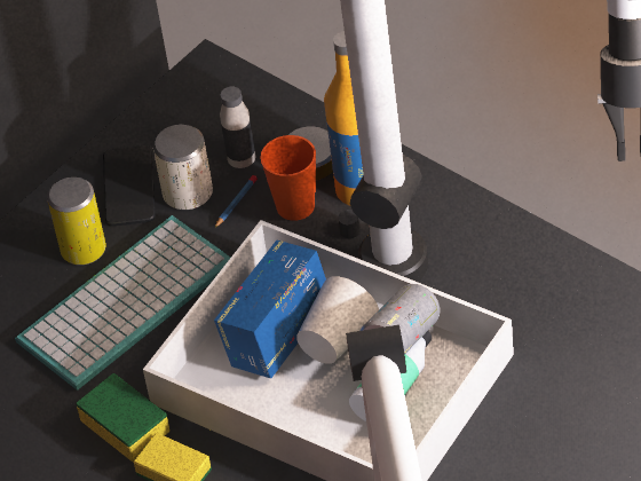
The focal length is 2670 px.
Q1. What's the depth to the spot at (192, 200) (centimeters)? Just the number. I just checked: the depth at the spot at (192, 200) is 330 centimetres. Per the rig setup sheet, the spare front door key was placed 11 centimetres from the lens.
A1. 330

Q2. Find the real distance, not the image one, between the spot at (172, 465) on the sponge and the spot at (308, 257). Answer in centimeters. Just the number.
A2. 30

